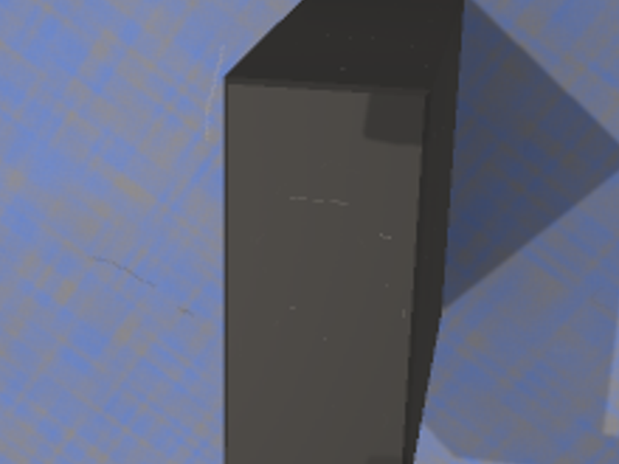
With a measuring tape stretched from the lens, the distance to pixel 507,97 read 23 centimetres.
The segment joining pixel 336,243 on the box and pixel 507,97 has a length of 7.5 centimetres.
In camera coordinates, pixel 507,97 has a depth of 23 centimetres.
